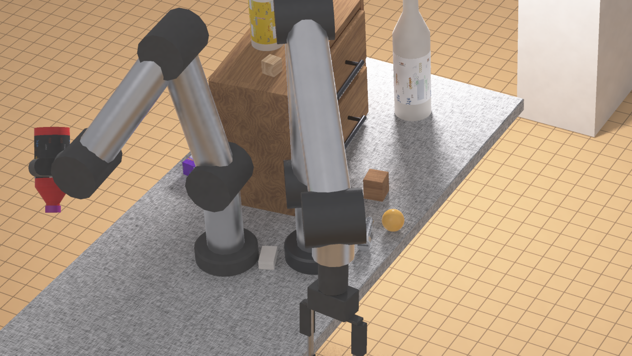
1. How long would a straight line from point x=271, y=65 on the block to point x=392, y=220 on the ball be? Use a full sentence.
The distance from point x=271, y=65 on the block to point x=392, y=220 on the ball is 0.37 m.
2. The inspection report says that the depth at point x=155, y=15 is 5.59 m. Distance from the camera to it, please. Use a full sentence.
Relative to the camera, point x=155, y=15 sits at a depth of 5.59 m.
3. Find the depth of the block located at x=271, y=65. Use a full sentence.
Measured from the camera, the block located at x=271, y=65 is 3.65 m away.
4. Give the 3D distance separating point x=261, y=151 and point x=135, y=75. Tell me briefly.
Straight-line distance, point x=261, y=151 to point x=135, y=75: 0.38 m.
